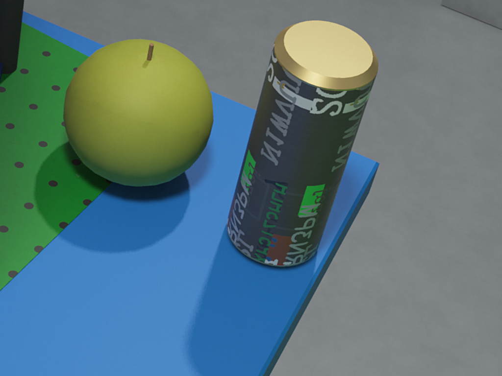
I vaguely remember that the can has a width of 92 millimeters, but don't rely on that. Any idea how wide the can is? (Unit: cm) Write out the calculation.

Depth ≈ 70.5 cm
Edge pixels: (251, 127), (347, 159)
Size in the image = √((347 - 251)² + (159 - 127)²) = 101 px
Focal length ≈ 1370 px
Real size = depth · size in the image / focal length = 70.5 · 101 / 1370 = 5.2 cm
